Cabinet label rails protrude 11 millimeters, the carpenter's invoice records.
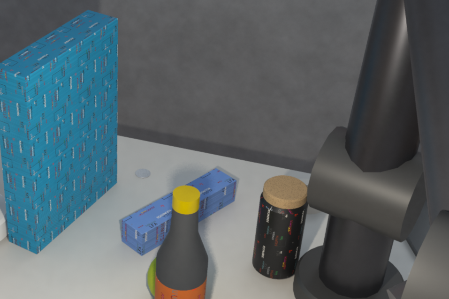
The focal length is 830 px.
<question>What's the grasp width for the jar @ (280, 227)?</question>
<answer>The true width of the jar @ (280, 227) is 61 millimeters.</answer>
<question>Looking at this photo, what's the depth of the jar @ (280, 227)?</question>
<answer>The jar @ (280, 227) is at a depth of 1065 millimeters.</answer>
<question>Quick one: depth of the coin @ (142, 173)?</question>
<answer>The coin @ (142, 173) has a depth from the camera of 1321 millimeters.</answer>
